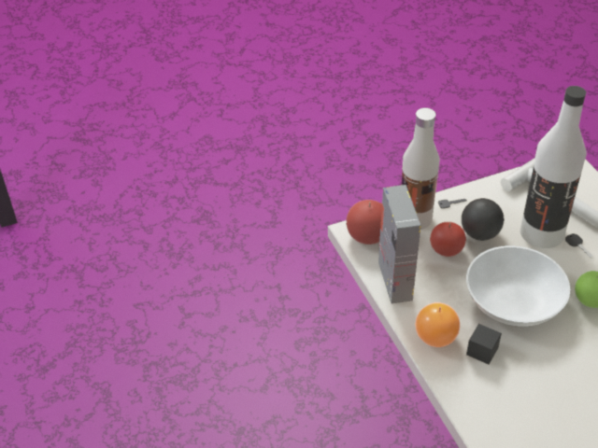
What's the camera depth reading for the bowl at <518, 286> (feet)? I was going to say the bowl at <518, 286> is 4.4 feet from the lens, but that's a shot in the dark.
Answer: 4.9 feet.
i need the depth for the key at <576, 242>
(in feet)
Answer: 5.2 feet.
